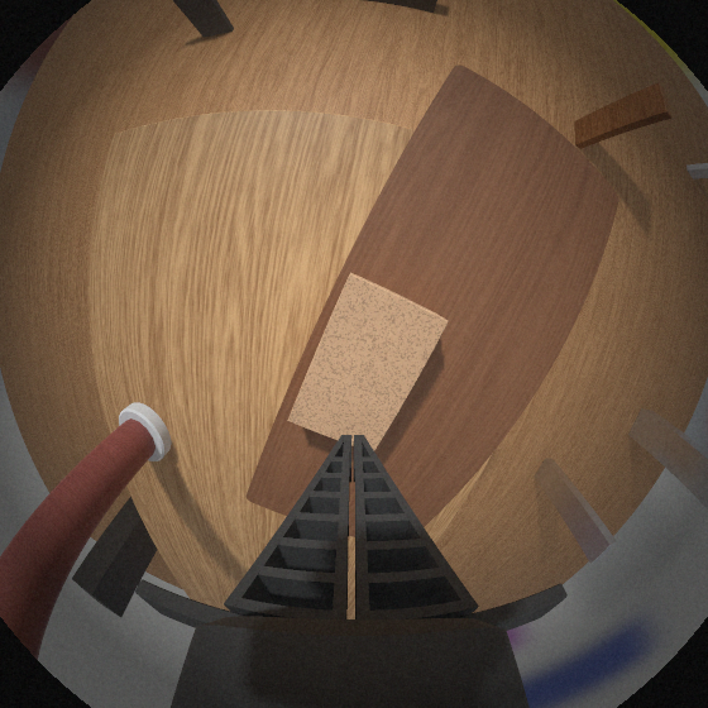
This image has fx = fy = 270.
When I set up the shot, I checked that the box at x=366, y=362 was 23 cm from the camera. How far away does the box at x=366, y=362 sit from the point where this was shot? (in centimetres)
23 cm
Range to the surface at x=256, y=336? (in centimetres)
about 26.6 cm
